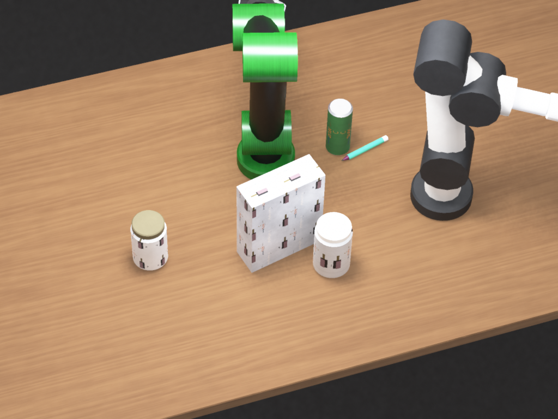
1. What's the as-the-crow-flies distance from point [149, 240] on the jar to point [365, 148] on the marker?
~57 cm.
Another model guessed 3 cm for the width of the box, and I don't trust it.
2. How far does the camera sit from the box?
~336 cm.
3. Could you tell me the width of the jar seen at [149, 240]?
~7 cm.
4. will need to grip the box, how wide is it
~20 cm.
